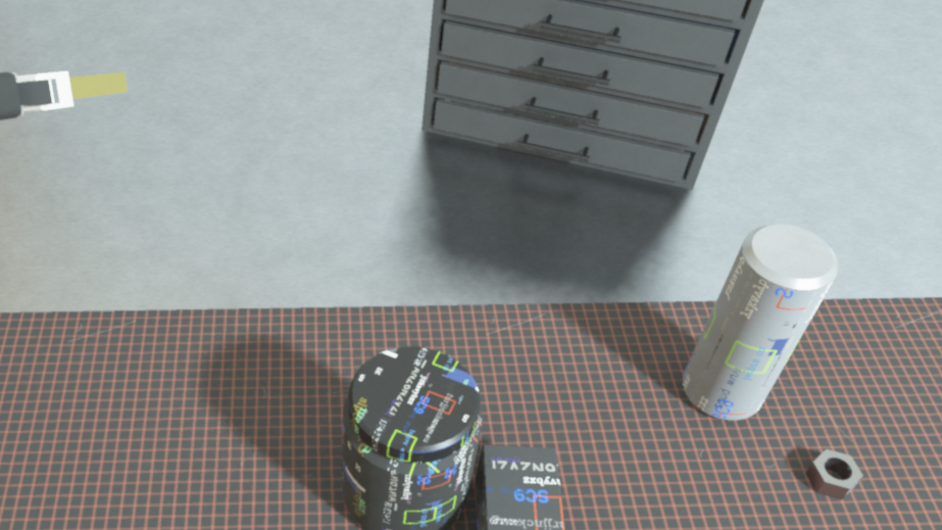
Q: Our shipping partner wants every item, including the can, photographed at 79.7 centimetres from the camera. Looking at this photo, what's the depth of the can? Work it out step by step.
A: True span ≈ 5.2 cm
Endpoints: (716, 301), (797, 342)
Span in the image = √((797 - 716)² + (342 - 301)²) = 91 px
Focal length ≈ 970 px
Distance = focal length × true span / span in the image = 970 × 5.2 / 91 = 55.4 cm
